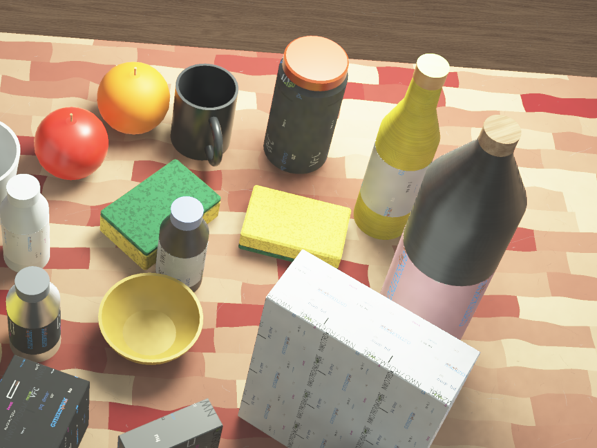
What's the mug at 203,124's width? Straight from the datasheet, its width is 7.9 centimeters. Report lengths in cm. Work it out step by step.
True span ~ 7.9 cm (as stated)
Answer: 7.9 cm
